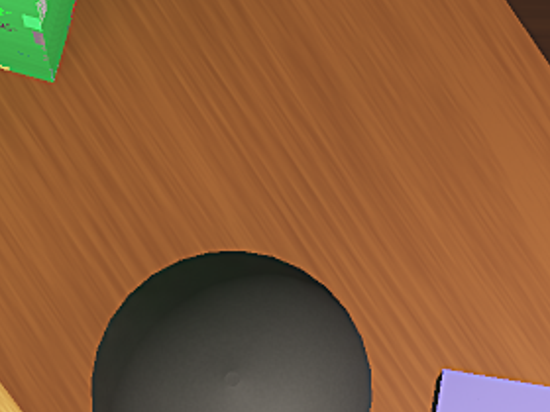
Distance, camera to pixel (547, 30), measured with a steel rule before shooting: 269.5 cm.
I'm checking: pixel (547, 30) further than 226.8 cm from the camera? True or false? true
